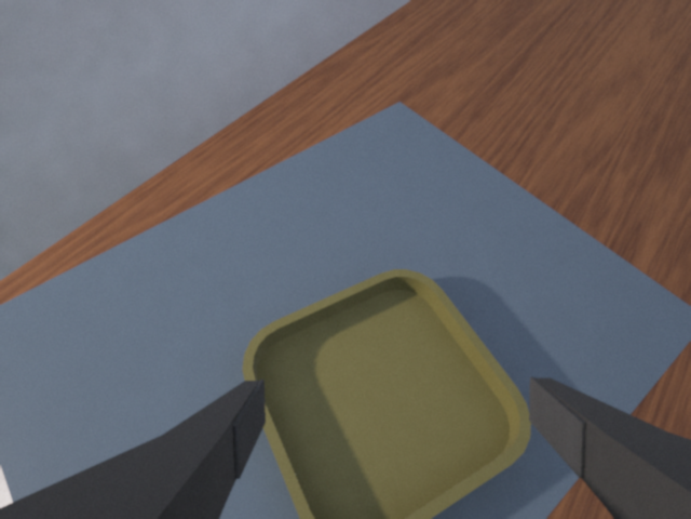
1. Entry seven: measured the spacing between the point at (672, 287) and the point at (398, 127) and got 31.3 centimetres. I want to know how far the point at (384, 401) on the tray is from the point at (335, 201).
It comes to 20.3 centimetres.
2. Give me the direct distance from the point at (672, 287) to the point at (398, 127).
31.3 centimetres, going by the figure you gave.
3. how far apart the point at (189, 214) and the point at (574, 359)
I get 36.3 centimetres.
